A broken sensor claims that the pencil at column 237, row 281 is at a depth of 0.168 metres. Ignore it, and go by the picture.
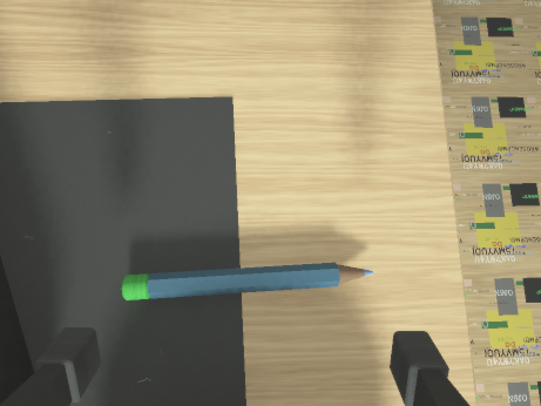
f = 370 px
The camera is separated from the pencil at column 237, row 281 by 0.158 metres.
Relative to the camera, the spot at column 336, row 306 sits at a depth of 0.17 metres.
